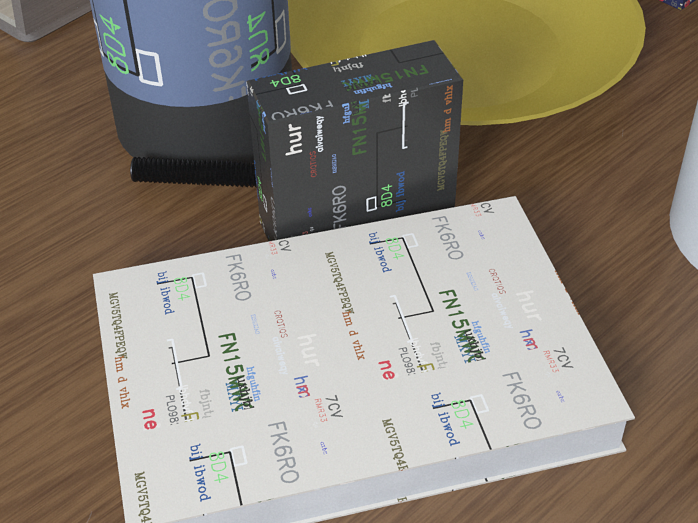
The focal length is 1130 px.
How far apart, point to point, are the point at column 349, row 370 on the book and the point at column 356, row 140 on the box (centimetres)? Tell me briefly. Approximately 9.5 cm.
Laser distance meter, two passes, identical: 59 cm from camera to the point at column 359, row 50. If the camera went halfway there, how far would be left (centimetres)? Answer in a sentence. That comes to 29.5 cm.
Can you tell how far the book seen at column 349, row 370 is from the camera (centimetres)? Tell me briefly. 41.7 cm from the camera.
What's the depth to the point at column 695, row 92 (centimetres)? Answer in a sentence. The depth is 56.7 cm.
